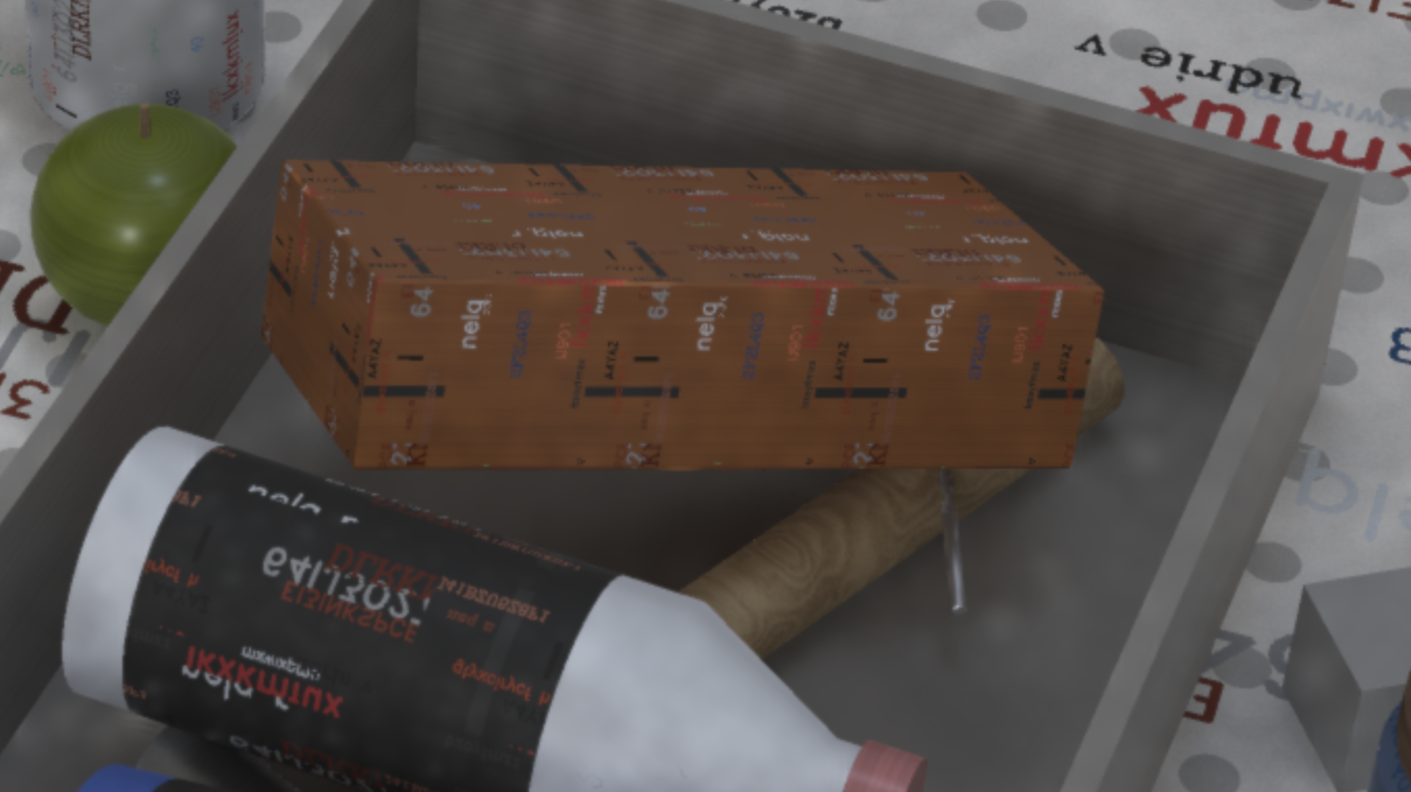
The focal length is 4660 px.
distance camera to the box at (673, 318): 1.078 m.
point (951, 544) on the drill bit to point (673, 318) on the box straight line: 0.106 m.
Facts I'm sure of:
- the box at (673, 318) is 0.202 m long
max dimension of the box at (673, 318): 0.202 m.
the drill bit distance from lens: 1.15 m.
